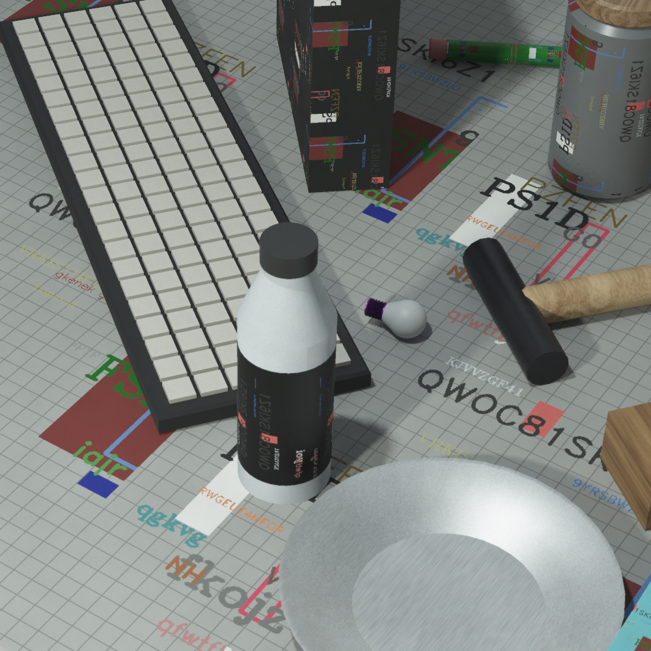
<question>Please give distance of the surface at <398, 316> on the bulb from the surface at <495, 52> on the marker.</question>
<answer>~311 millimetres</answer>
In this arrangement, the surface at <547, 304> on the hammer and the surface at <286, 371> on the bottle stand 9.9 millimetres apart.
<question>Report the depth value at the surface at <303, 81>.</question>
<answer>~1267 millimetres</answer>
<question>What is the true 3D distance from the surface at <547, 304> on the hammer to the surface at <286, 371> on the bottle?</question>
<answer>It looks closer to 232 millimetres, so I'd double-check that 9.9 millimetres.</answer>
